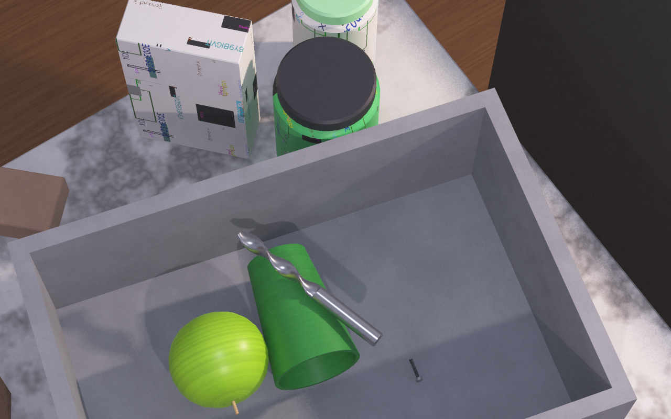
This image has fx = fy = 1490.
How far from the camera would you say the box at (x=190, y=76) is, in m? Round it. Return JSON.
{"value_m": 1.13}

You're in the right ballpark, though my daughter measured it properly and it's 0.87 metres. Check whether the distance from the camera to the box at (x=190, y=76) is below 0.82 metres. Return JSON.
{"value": false}

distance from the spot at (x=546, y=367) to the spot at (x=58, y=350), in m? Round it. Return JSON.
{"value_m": 0.29}

